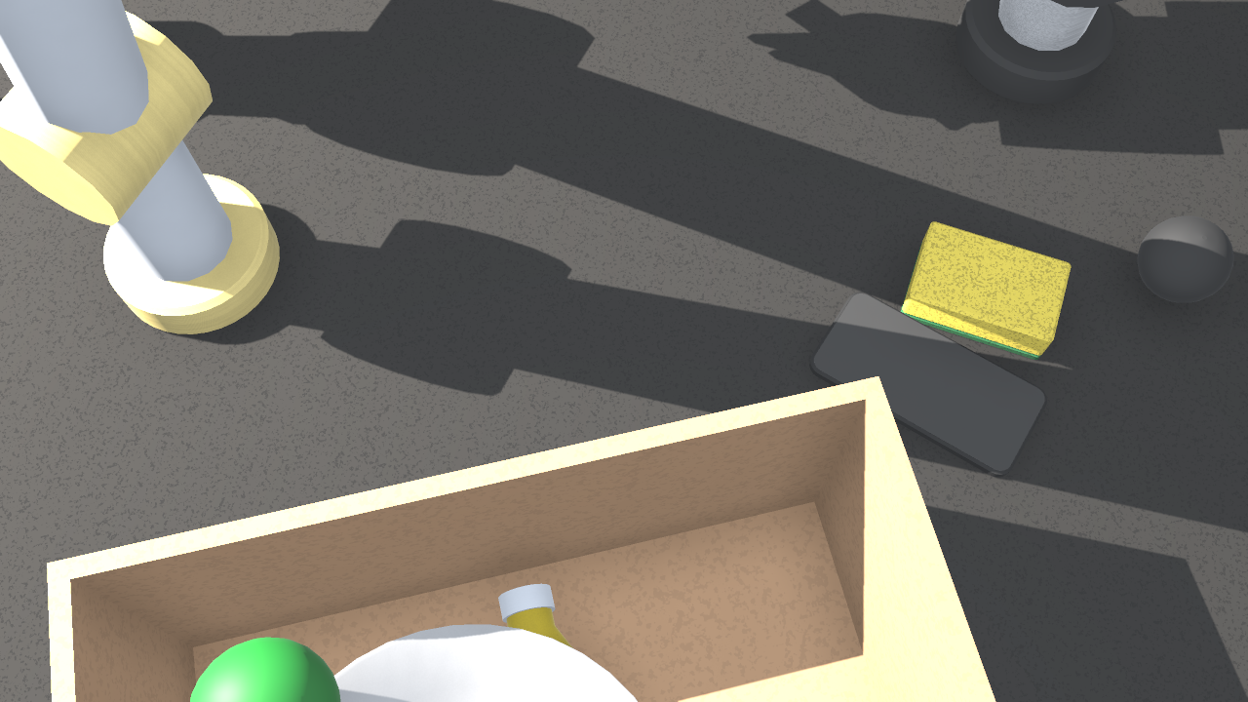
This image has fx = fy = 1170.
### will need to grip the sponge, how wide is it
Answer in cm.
6.6cm

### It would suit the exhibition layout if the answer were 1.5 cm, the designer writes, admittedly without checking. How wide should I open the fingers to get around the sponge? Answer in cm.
6.6cm

